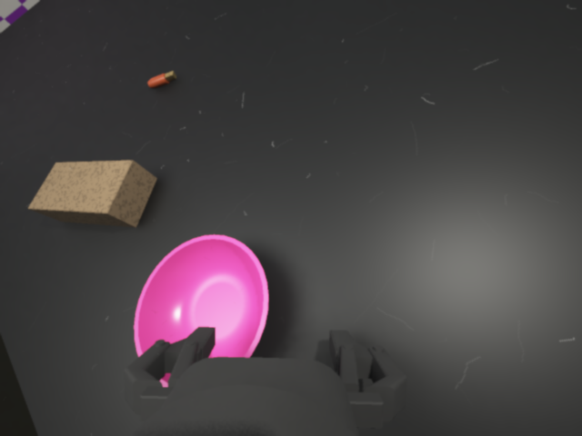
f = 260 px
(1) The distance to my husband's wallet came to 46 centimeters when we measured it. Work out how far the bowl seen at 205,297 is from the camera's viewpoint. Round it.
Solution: Its depth is about 20 centimeters.
